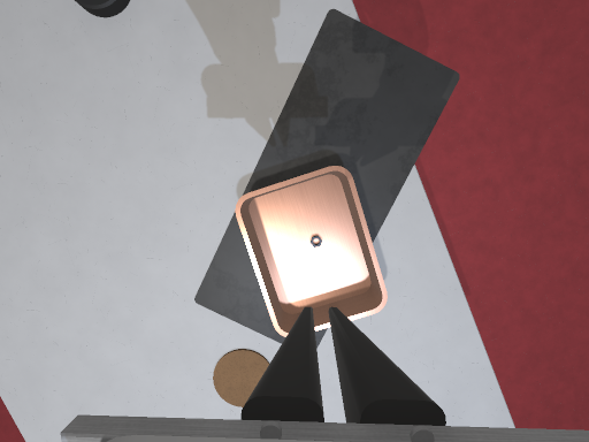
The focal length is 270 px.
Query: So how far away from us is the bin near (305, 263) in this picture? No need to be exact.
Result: 43 centimetres
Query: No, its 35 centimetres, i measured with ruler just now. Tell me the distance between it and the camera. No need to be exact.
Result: 35 centimetres
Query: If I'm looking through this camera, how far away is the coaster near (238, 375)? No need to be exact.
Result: 37 centimetres
